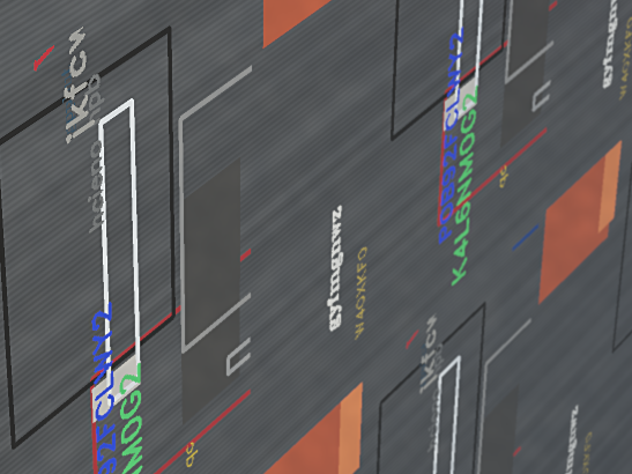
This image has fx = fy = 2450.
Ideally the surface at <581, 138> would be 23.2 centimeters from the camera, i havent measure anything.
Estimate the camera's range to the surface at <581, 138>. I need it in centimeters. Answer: 28.7 centimeters
